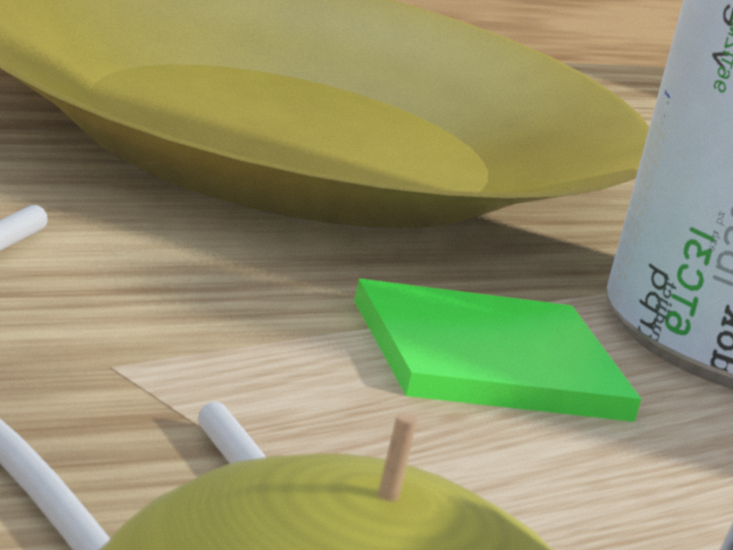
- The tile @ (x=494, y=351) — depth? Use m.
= 0.53
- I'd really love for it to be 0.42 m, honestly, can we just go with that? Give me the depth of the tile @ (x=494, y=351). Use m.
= 0.53
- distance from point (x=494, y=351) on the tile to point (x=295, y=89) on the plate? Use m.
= 0.18
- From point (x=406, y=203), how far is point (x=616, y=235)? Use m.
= 0.08
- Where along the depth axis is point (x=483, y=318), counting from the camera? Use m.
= 0.54
